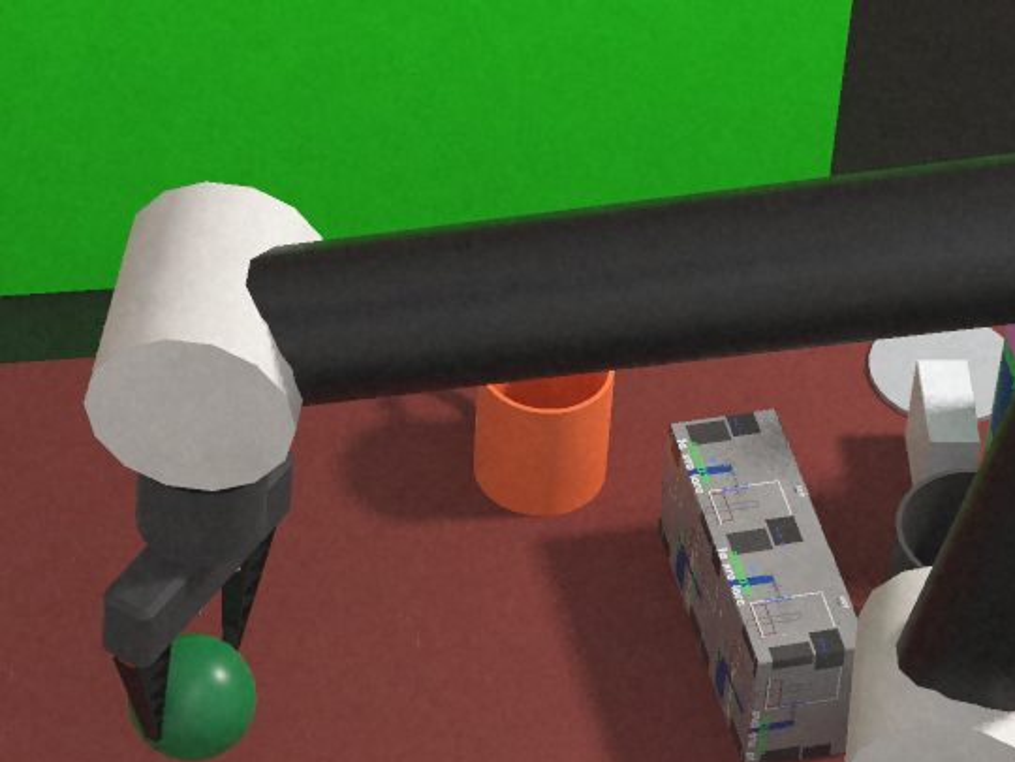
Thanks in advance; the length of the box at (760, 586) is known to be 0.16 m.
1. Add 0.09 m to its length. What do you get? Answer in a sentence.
Going by the figure you gave, it's 0.25 m.
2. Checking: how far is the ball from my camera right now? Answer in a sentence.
That's 1.75 m.
